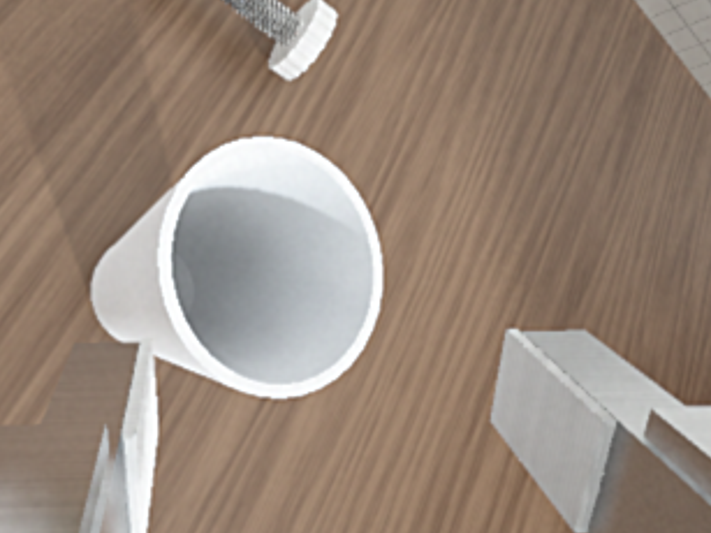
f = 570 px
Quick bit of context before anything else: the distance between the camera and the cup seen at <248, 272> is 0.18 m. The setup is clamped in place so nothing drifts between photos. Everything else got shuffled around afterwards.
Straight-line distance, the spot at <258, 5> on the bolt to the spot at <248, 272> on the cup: 0.11 m.
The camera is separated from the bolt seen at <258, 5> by 0.22 m.
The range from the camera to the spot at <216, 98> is 0.22 m.
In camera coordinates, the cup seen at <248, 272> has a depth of 0.18 m.
